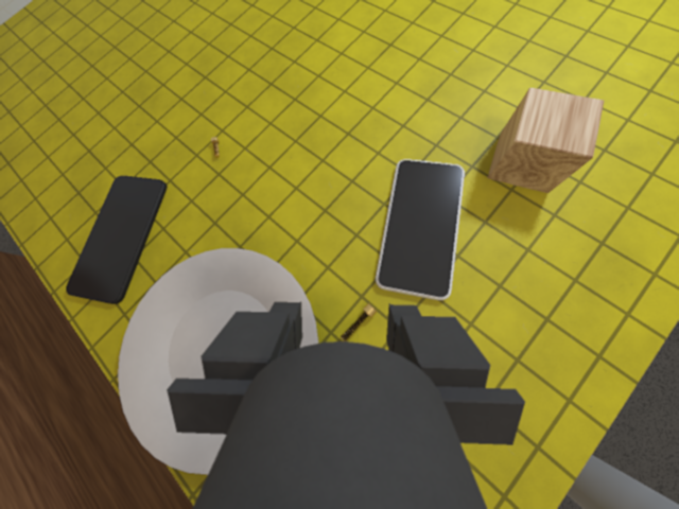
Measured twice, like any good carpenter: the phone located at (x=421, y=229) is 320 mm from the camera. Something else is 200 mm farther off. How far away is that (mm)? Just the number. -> 520
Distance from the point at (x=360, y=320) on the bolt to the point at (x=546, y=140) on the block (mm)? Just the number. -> 266
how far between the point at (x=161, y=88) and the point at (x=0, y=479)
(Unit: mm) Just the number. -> 715
